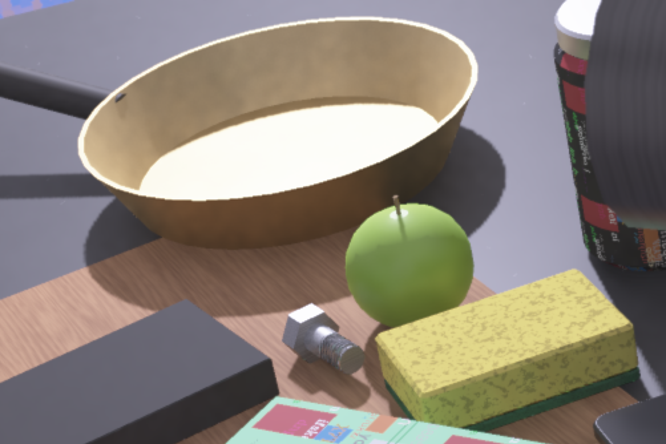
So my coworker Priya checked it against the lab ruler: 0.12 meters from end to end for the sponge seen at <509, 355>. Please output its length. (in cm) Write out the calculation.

True size: about 12.0 cm (your figure)
Answer: 12.0 cm
